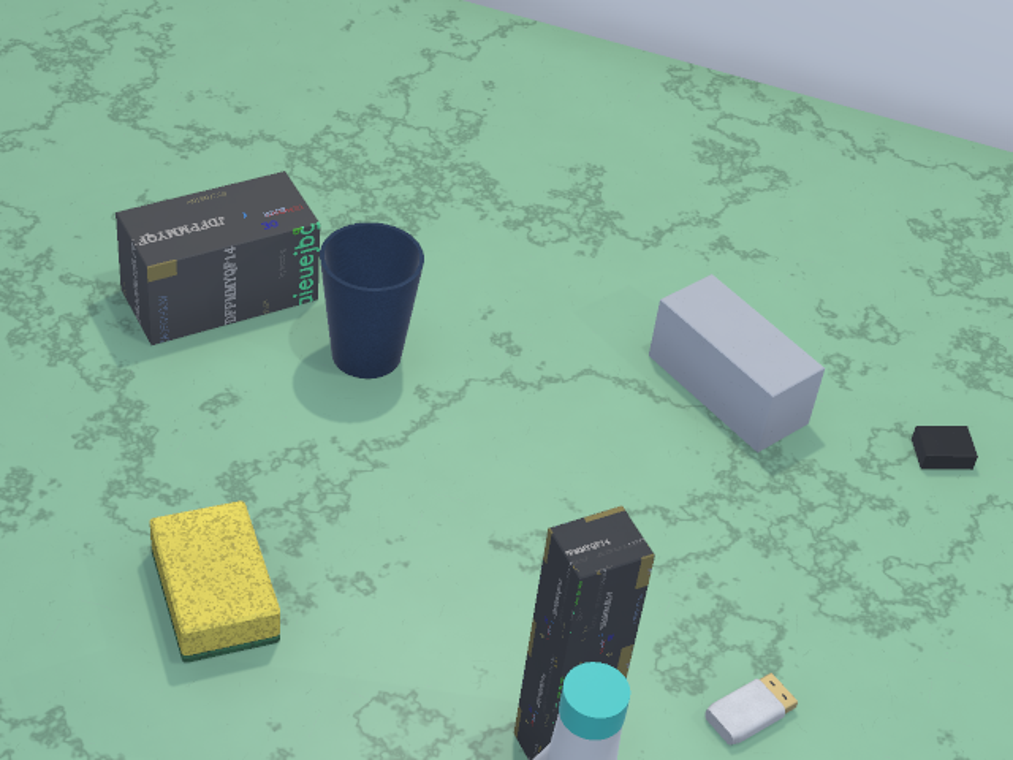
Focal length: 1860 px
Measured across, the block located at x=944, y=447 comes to 0.04 metres.
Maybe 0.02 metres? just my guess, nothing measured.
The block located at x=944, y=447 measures 0.04 metres across.
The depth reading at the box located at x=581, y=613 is 0.95 metres.
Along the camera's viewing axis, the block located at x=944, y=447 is 1.26 metres out.
